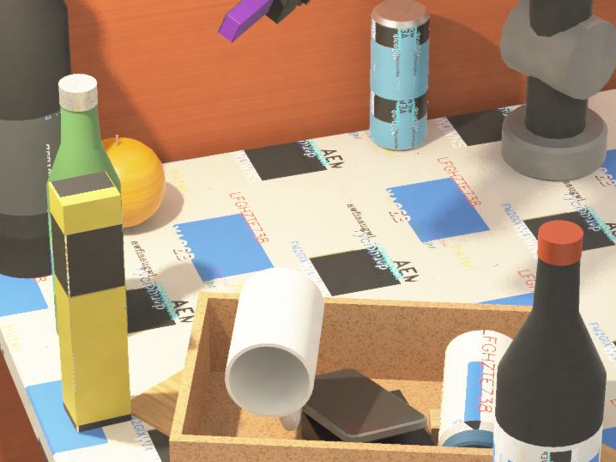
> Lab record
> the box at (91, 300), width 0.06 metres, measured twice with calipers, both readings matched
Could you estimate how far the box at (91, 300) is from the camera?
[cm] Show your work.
Actual span ~ 6.0 cm (your figure)
Edges: (57, 304), (125, 299)
Span in pixels = sqrt((125 - 57)**2 + (304 - 299)**2) = 68 px
Focal length ~ 2640 px
Distance = focal length * actual span / span in pixels = 2640 * 6.0 / 68 = 232.9 cm
